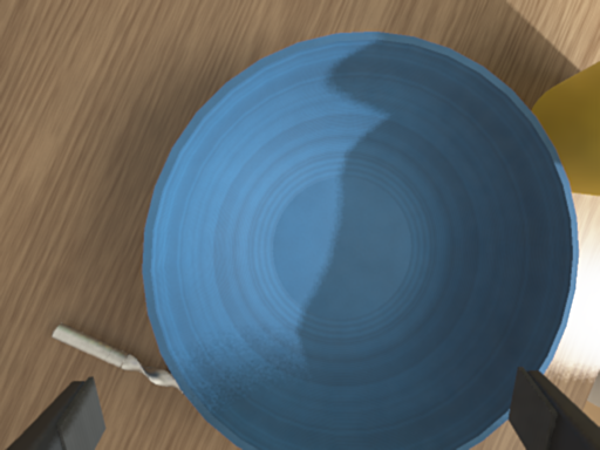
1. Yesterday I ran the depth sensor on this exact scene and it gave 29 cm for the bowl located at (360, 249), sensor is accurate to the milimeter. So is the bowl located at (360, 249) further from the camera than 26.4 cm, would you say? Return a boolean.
True
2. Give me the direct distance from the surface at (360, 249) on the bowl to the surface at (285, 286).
Approx. 5.7 cm.
